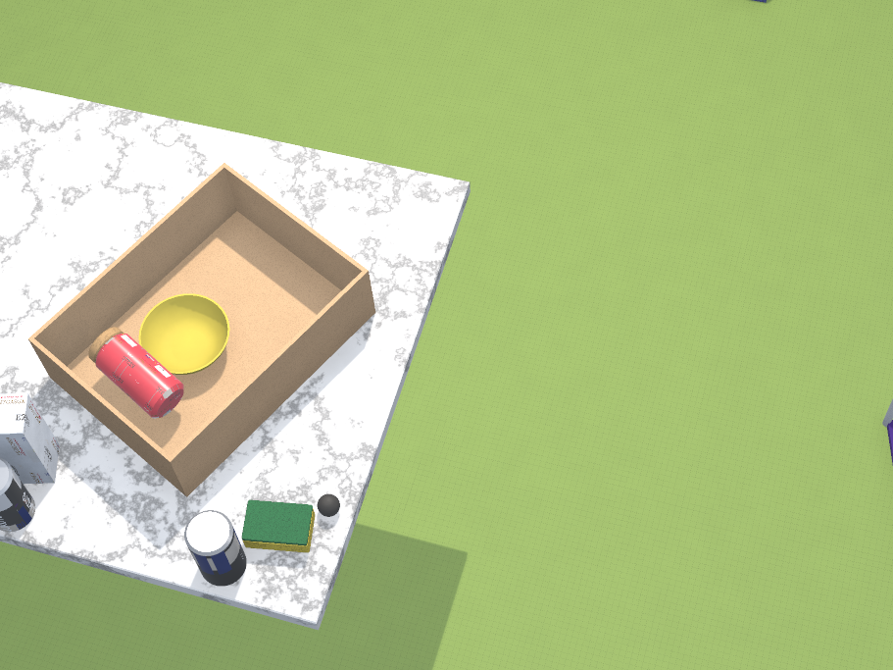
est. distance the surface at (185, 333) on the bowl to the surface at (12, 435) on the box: 1 ft
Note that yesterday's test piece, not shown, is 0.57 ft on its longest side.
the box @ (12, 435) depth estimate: 7 ft
